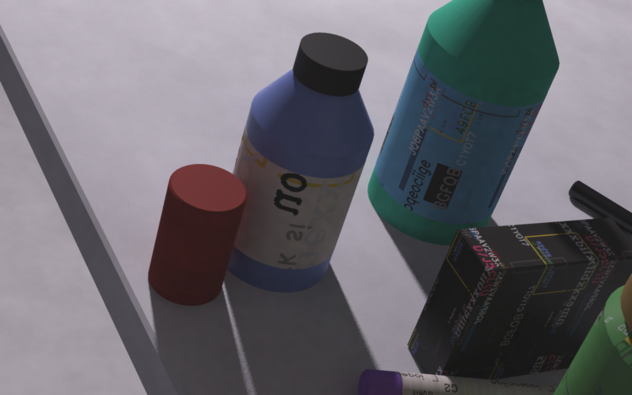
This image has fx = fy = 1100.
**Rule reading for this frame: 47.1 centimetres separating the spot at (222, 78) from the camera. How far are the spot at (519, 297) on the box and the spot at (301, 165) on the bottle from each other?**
Approx. 7.9 centimetres

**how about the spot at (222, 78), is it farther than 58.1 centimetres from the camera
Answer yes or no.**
No

